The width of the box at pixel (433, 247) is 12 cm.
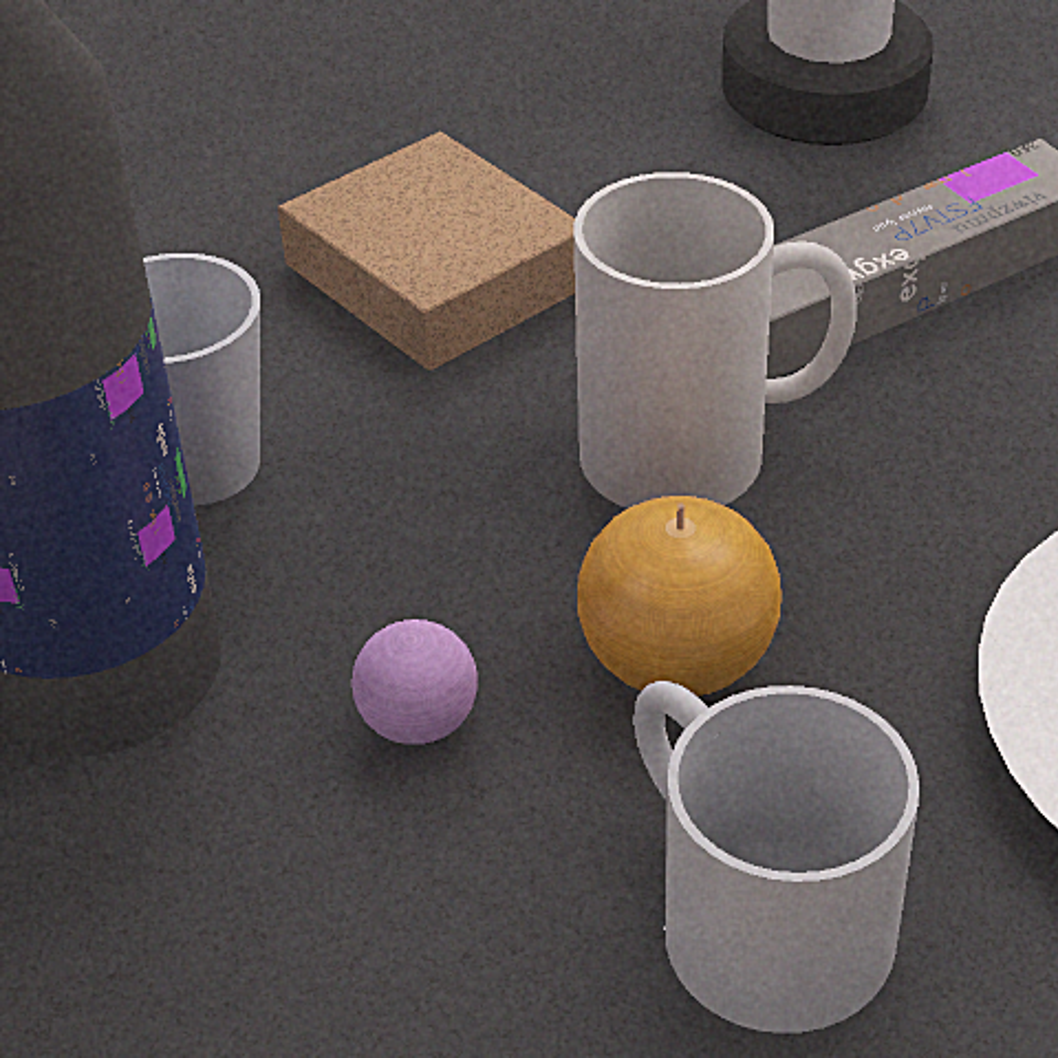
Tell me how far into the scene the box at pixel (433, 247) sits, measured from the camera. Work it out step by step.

Real size ≈ 12.0 cm (as stated)
Edges: (333, 299), (533, 192)
Size in pixels = √((533 − 333)² + (299 − 192)²) = 227 px
Focal length ≈ 2040 px
Depth = focal length × real size / size in pixels = 2040 × 12.0 / 227 = 107.8 cm
